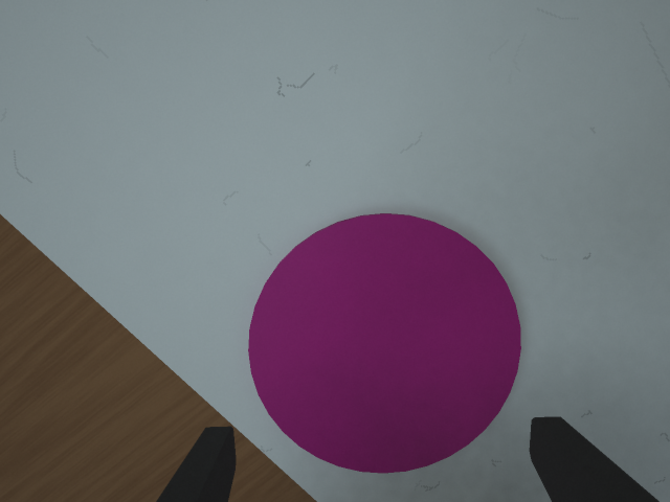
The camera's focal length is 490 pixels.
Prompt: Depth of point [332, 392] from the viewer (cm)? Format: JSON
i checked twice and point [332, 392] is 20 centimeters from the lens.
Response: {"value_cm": 20}

